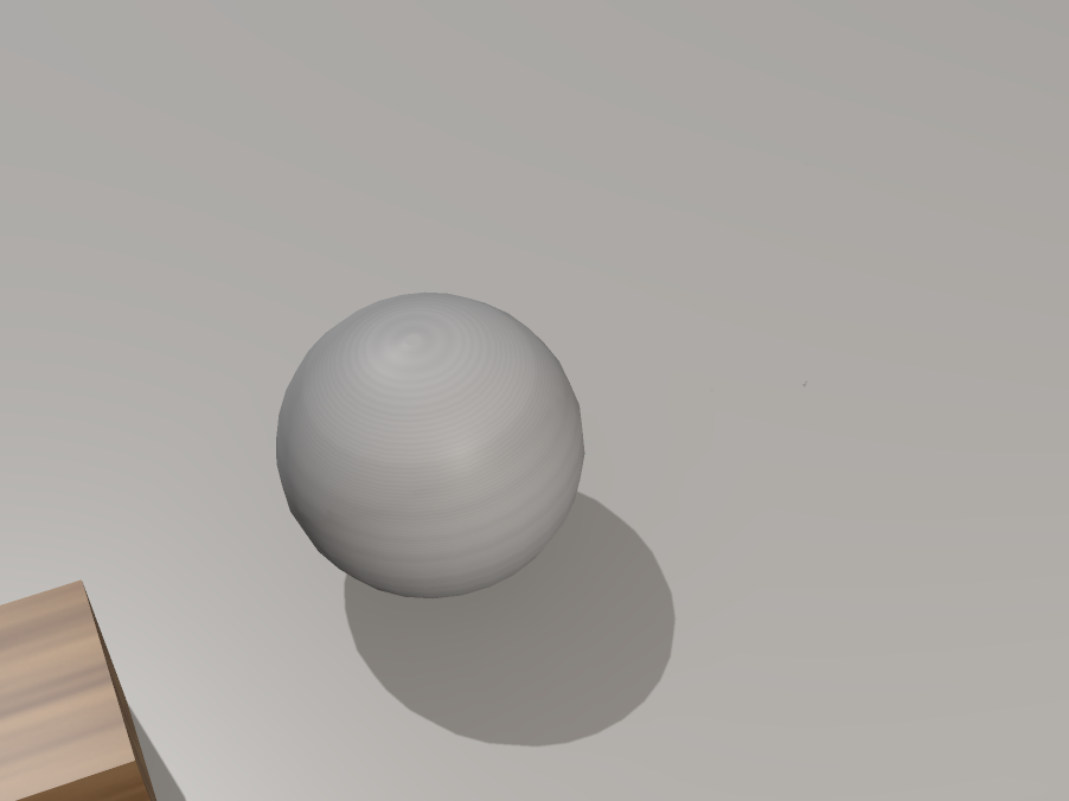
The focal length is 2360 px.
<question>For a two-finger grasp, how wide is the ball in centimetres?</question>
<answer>roughly 5.5 cm</answer>
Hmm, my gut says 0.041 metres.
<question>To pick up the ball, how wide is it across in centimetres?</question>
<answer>roughly 5.5 cm</answer>
